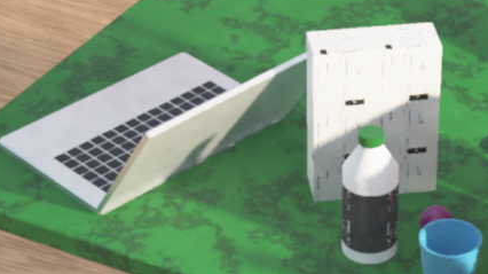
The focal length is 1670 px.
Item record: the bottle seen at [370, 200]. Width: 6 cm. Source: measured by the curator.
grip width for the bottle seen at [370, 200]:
6 cm
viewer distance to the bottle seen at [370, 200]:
181 cm
